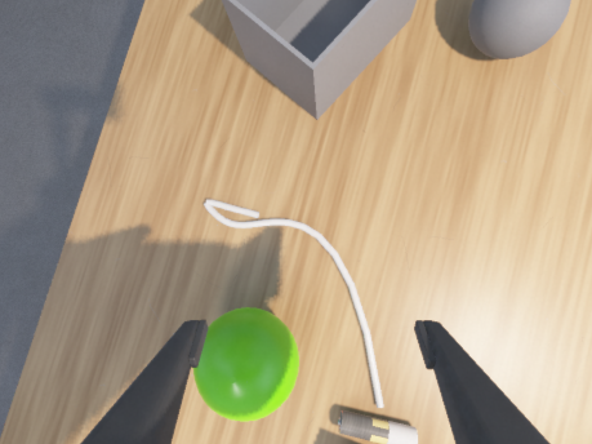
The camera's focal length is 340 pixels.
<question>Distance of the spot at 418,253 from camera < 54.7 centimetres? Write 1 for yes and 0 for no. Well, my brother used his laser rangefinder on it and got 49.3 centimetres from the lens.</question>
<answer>1</answer>
